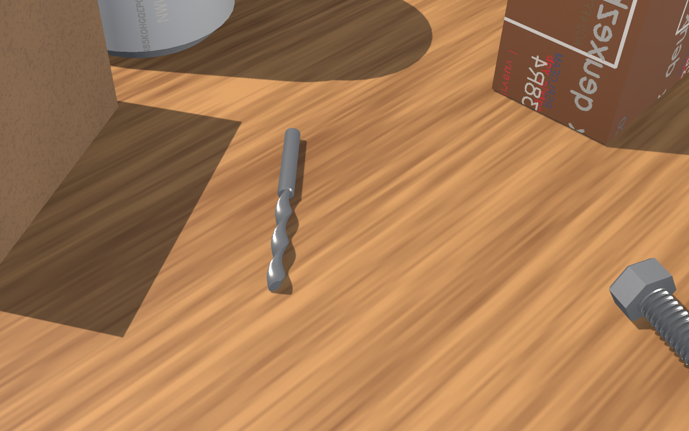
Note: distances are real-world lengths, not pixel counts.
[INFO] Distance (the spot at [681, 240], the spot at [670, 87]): 69 mm
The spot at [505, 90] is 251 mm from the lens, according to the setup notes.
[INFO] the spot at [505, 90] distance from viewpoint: 251 mm
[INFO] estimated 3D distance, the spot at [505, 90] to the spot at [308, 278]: 96 mm
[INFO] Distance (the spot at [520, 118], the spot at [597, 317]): 76 mm
